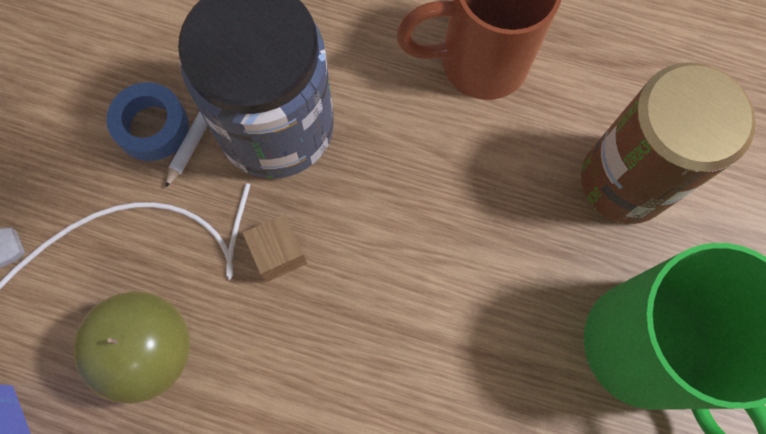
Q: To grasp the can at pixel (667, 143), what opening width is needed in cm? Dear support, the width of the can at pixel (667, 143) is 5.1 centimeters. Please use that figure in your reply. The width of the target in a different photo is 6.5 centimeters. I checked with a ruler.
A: The stated value is 5.1 centimeters.
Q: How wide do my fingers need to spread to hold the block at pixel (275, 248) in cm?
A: 2.3 centimeters
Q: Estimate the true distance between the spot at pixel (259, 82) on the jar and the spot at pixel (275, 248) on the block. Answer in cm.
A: Straight line: 9.3 centimeters.
